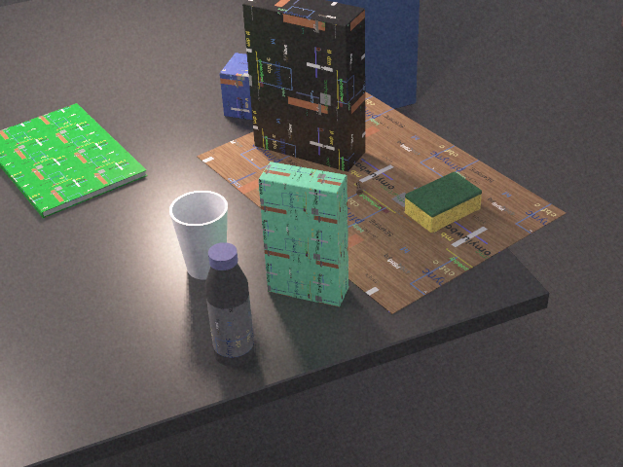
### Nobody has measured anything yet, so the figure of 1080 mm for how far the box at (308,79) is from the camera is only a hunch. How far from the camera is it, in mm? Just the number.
1307

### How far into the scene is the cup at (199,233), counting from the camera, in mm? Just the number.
1146

